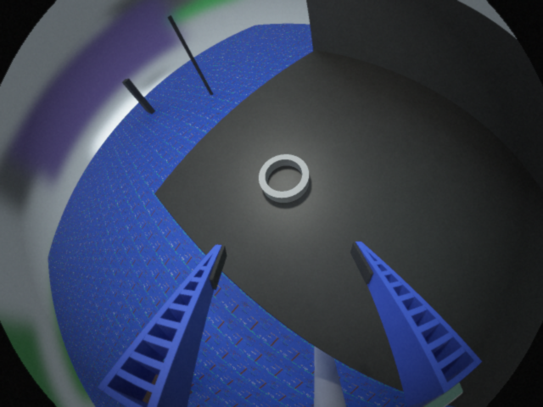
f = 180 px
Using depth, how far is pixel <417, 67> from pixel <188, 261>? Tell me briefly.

~1.711 meters

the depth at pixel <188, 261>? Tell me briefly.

It's roughly 1.231 meters from the lens.

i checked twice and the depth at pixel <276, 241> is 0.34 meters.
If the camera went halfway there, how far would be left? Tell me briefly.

Going by the figure you gave, it's 0.17 meters.

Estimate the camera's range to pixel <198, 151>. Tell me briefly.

The depth is 0.485 meters.

